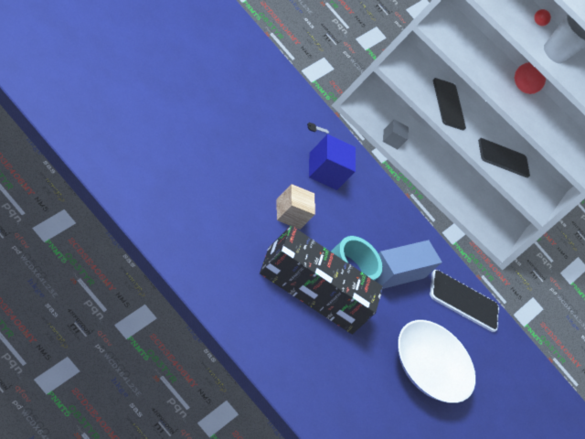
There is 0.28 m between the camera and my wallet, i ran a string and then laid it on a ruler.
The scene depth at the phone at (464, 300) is 3.86 m.
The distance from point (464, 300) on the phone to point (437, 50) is 1.1 m.
